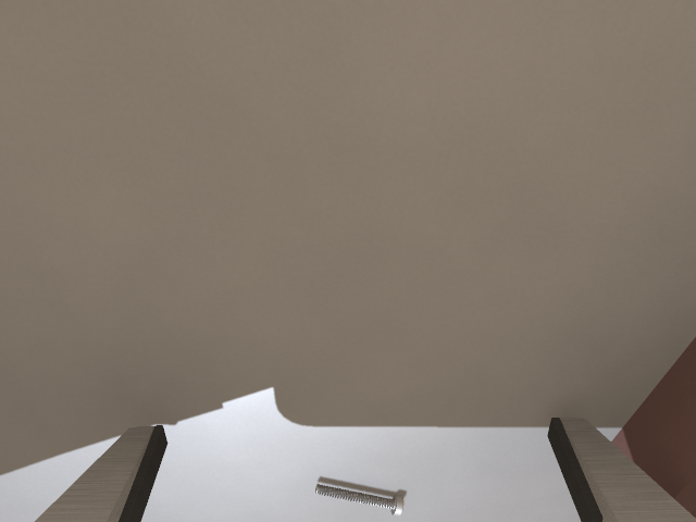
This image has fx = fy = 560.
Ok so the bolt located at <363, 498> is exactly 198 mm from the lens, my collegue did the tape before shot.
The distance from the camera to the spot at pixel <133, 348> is 169 mm.
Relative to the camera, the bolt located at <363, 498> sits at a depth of 198 mm.
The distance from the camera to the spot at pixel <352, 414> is 182 mm.
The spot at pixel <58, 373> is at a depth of 175 mm.
